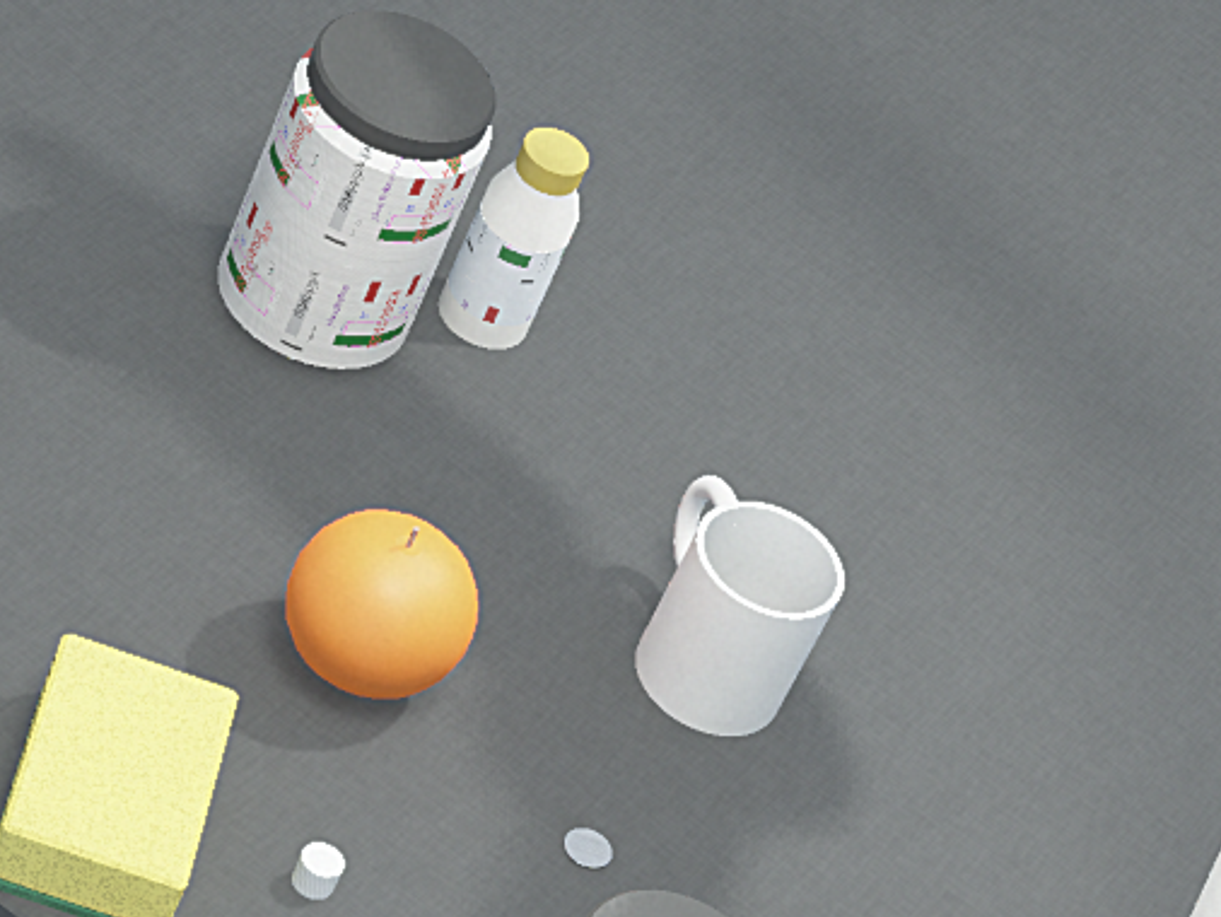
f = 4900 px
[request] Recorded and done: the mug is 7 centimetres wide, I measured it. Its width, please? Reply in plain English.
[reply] It's 7 centimetres, as stated.
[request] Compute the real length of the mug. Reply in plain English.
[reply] 11 centimetres.
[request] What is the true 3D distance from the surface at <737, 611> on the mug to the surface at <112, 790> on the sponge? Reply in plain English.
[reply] Straight line: 31 centimetres.
